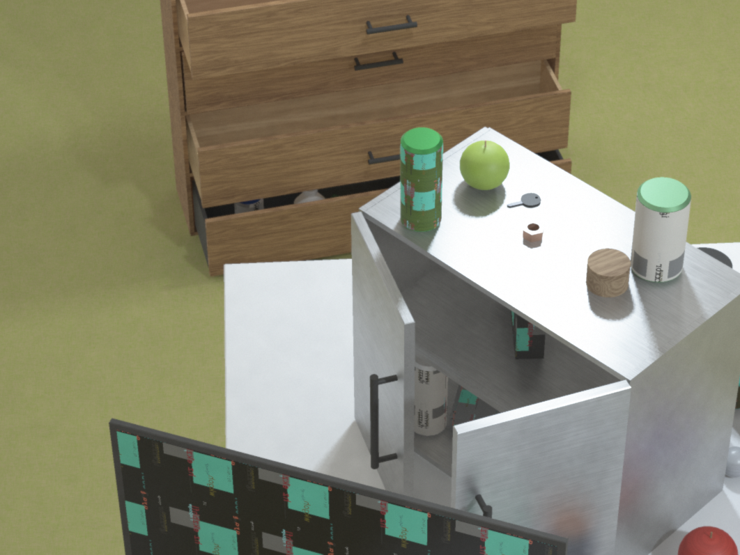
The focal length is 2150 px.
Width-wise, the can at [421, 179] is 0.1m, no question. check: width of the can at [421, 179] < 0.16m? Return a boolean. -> true
